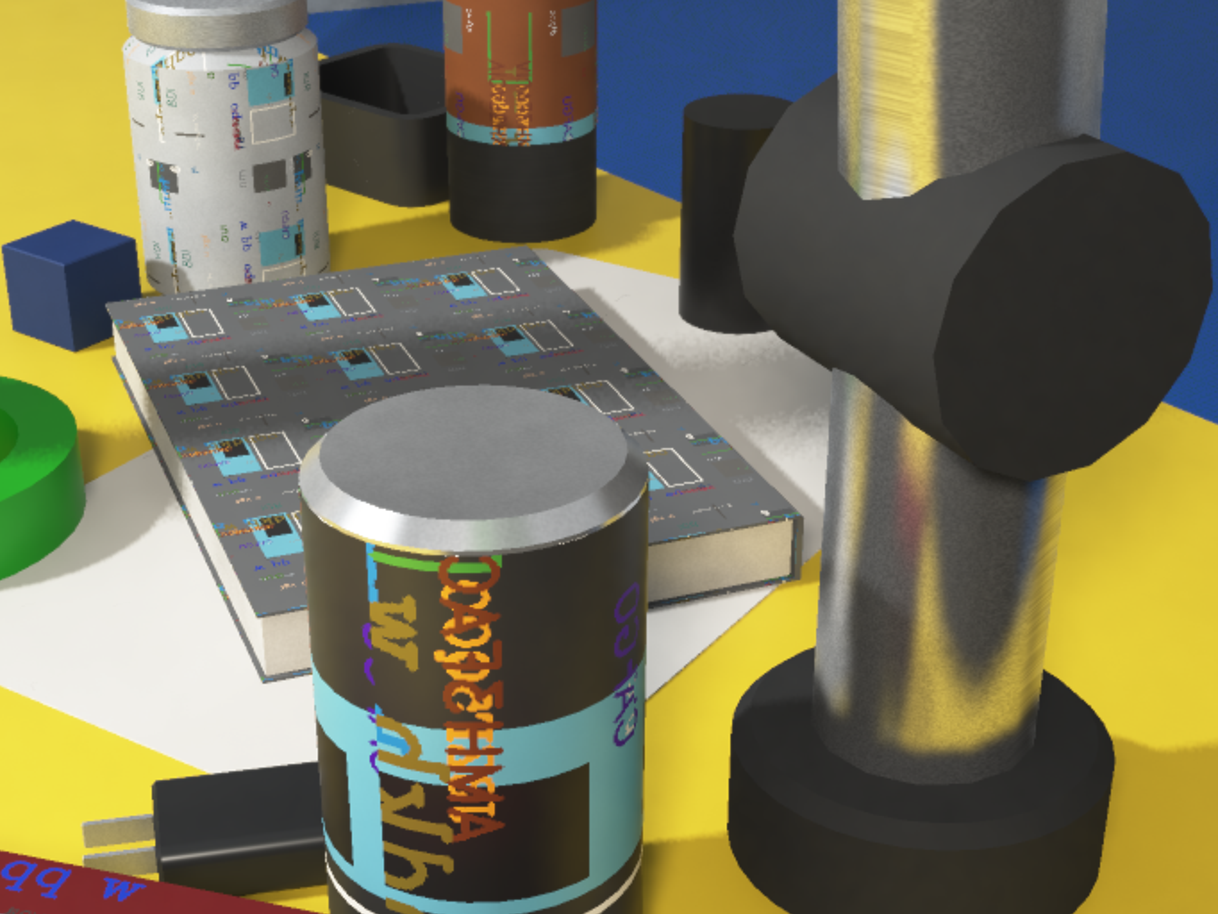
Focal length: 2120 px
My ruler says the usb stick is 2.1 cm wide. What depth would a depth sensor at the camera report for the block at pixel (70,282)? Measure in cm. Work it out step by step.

True size: about 4.7 cm
Endpoints: (7, 294), (138, 276)
Size in pixels = sqrt((138 - 7)^2 + (294 - 276)^2) = 132 px
Distance from the camera = focal length * true size / size in pixels = 2120 * 4.7 / 132 = 75.5 cm
